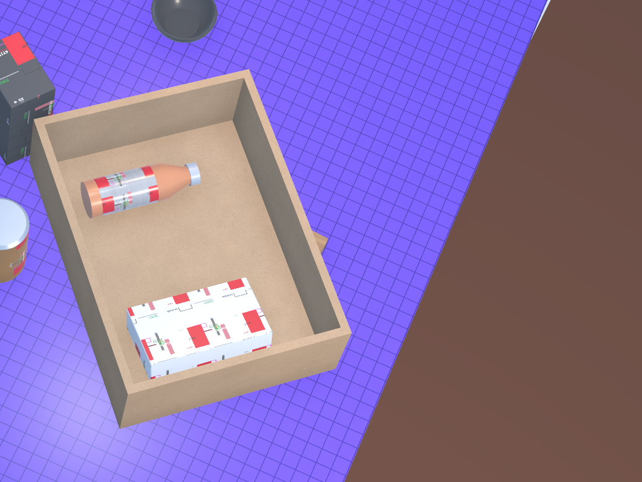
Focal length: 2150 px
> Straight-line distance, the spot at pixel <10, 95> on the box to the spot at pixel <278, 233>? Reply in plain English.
About 0.41 m, straight-line.
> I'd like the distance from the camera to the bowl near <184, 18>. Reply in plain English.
Looks like 3.04 m.
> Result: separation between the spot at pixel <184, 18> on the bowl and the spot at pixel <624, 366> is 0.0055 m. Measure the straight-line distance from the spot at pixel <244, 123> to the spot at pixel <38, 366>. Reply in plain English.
Close to 0.44 m.
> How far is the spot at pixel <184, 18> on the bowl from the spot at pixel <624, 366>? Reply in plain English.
About 1.32 m, going by the photo. Is 0.0055 m a typo?
